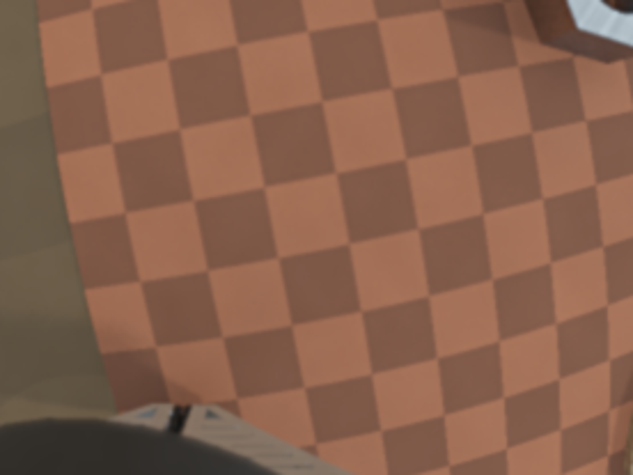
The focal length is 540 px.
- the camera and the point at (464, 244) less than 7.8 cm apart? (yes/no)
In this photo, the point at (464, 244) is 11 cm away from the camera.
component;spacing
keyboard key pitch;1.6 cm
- no
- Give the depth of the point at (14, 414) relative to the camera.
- 11 cm
